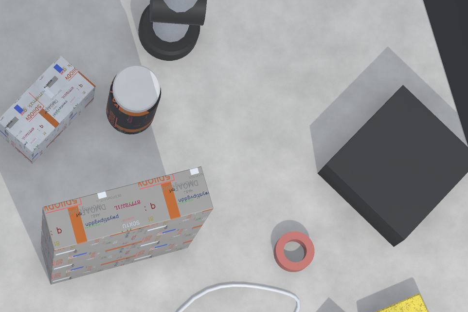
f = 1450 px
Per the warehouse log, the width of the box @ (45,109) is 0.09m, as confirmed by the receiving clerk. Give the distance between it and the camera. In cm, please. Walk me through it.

Physical size = 9.0 cm (your figure)
Opposite edges: (26, 90), (66, 128)
Size in pixels = √((66 - 26)² + (128 - 90)²) = 55 px
Depth = focal length · physical size / size in pixels = 1450 · 9.0 / 55 = 237.3 cm
